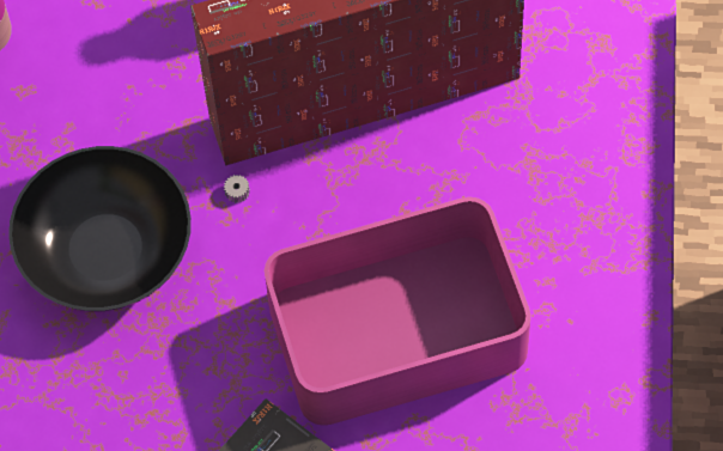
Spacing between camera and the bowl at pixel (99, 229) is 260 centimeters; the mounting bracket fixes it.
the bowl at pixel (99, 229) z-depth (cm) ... 260
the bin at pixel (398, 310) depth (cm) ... 255
